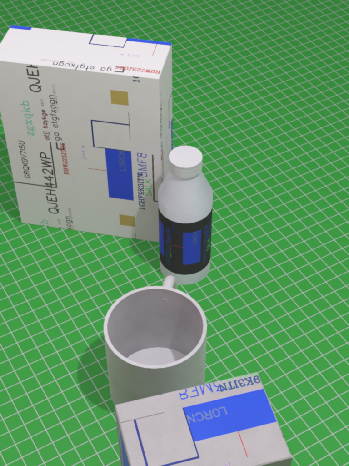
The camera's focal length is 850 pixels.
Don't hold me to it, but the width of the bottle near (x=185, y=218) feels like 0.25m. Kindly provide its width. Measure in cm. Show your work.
Depth ≈ 79.7 cm
Edges: (158, 215), (211, 215)
Span in pixels = 211 − 158 = 53 px
Real span = depth × span in pixels / focal length = 79.7 × 53 / 850 = 5.0 cm
